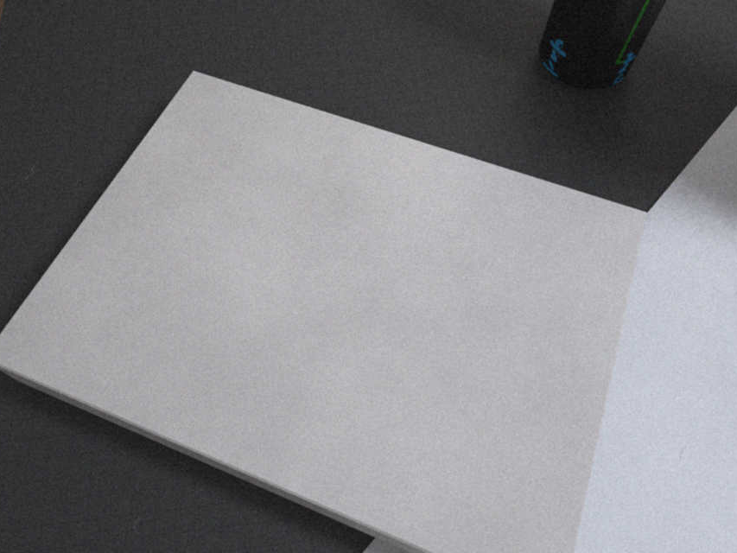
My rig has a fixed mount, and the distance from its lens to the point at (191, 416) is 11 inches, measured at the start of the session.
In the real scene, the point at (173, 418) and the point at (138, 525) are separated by 2.5 inches, point to point.
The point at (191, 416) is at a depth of 11 inches.
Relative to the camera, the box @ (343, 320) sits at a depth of 11.9 inches.
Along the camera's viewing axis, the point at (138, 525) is 11.6 inches out.
